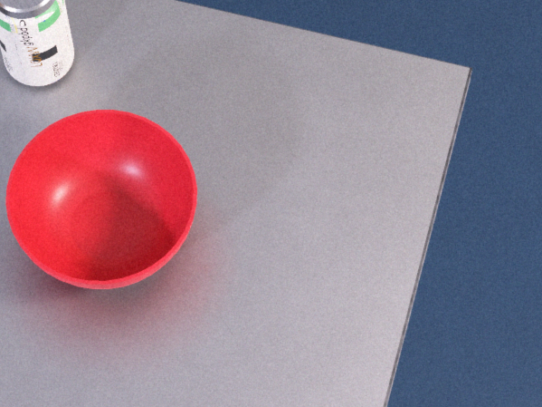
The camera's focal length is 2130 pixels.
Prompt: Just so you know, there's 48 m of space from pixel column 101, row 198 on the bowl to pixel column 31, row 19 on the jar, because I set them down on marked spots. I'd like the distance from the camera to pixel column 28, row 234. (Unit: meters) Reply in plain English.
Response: It's 1.77 m away.

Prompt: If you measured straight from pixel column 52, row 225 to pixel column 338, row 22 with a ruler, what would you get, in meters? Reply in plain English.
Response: roughly 1.16 m

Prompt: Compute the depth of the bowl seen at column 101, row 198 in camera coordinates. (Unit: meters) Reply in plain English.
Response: Roughly 1.81 m.

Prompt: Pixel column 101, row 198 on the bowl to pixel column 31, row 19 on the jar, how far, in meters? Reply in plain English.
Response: It looks closer to 0.17 m, so I'd double-check that 48 m.

